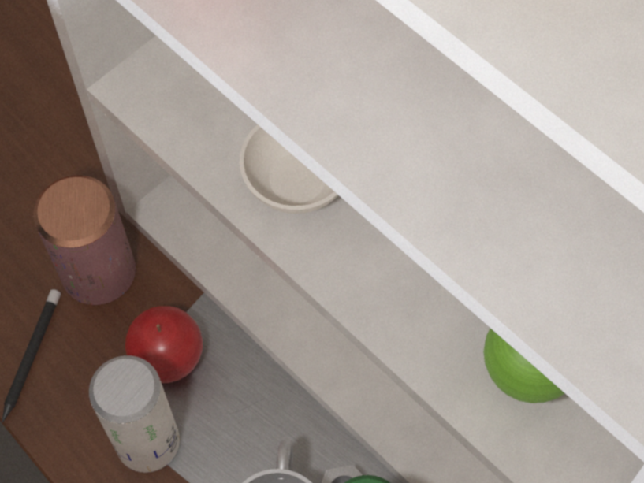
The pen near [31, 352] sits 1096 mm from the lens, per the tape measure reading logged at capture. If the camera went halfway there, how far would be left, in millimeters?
548 mm.
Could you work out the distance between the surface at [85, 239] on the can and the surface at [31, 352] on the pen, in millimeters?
138 mm.
